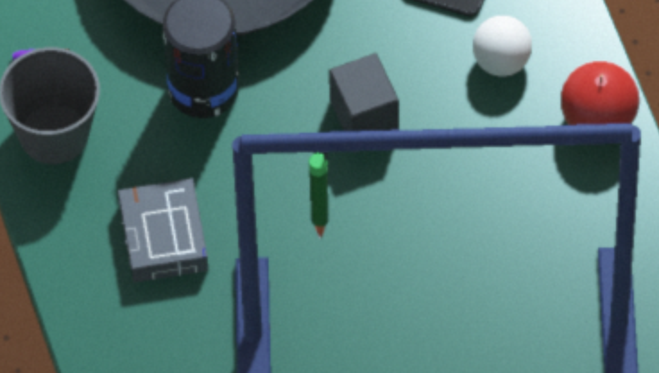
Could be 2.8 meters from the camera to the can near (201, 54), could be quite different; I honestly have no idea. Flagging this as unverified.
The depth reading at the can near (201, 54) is 4.8 meters.
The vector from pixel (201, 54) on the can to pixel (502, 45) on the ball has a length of 0.3 meters.
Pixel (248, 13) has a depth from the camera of 4.9 meters.
